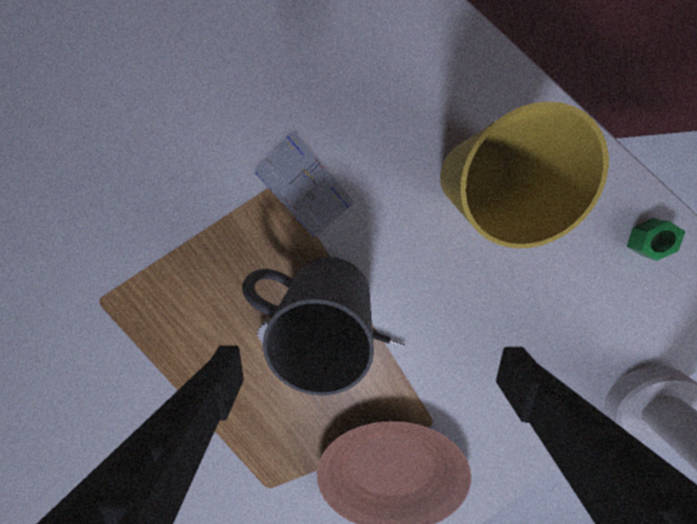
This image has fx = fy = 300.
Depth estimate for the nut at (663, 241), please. 29 centimetres.
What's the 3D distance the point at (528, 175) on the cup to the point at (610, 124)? 65.2 centimetres.
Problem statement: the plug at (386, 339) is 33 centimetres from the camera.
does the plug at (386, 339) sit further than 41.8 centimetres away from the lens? No.
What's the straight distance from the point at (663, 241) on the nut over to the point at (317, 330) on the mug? 34 centimetres.
